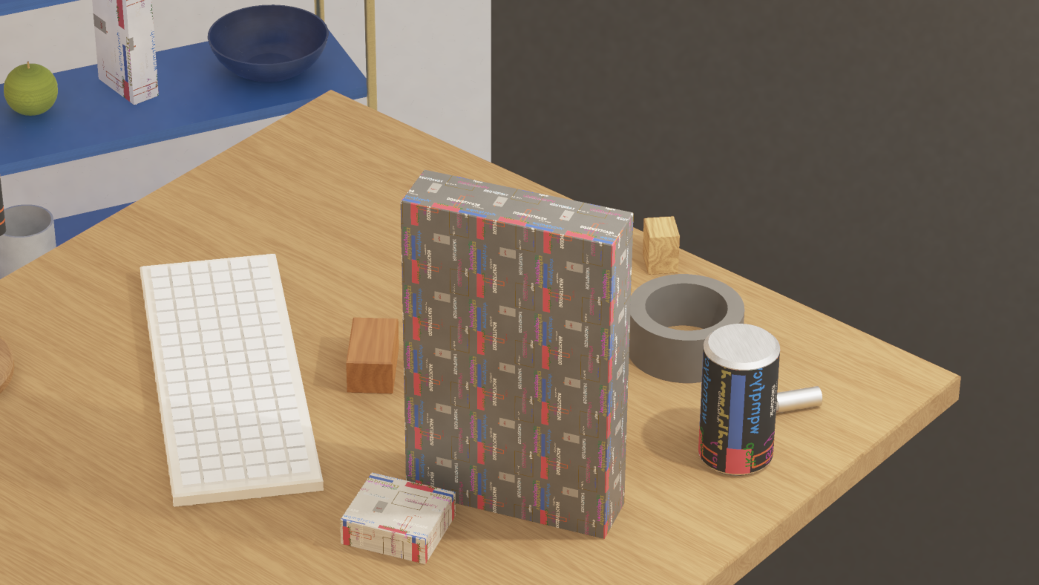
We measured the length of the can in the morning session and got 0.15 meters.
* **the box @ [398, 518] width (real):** 0.09 meters
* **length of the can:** 0.15 meters
